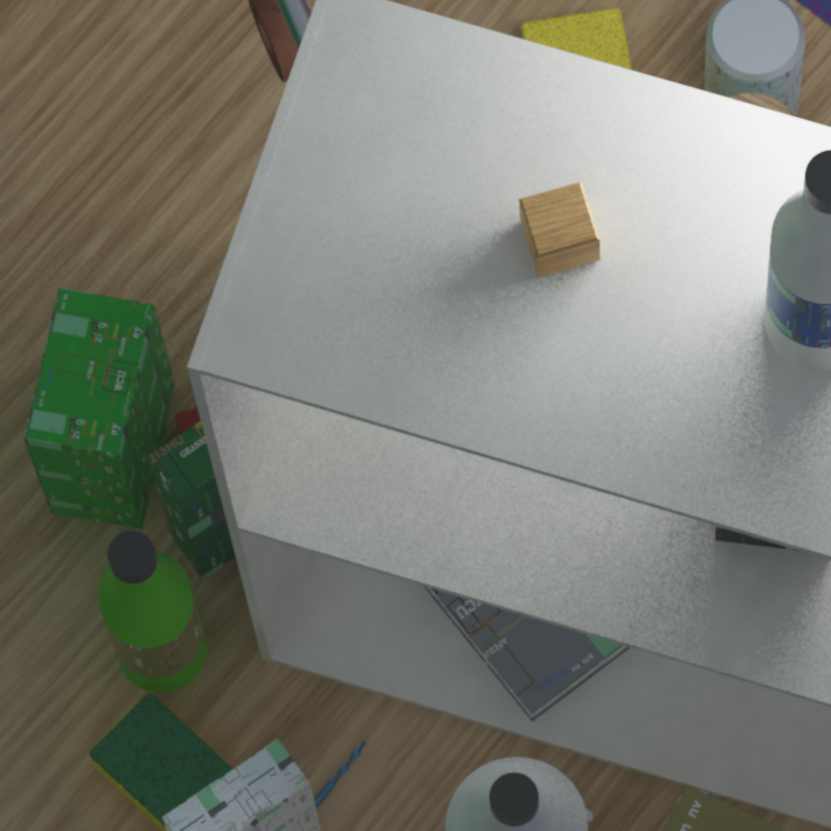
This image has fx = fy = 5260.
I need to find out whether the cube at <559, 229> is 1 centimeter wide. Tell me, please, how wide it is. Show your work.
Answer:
Distance ≈ 291.6 cm
Endpoints: (526, 238), (593, 219)
Span in pixels = √((593 − 526)² + (238 − 219)²) = 70 px
True span = distance × span in pixels / focal length = 291.6 × 70 / 5260 = 3.9 cm
